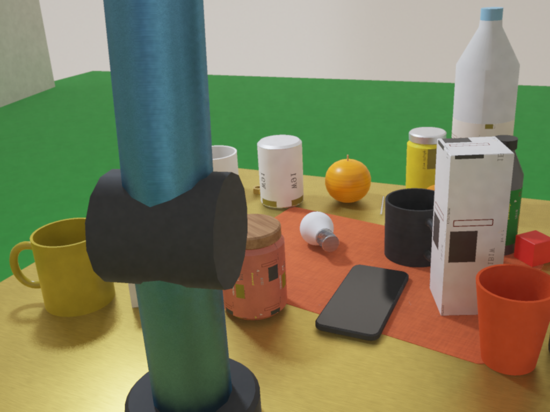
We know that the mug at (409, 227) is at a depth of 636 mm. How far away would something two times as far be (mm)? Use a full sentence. That comes to 1272 mm.
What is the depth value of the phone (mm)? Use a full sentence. Measured from the camera, the phone is 578 mm away.
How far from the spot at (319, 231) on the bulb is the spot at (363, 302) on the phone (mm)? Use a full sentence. As the crow flies, the spot at (363, 302) on the phone to the spot at (319, 231) on the bulb is 127 mm.
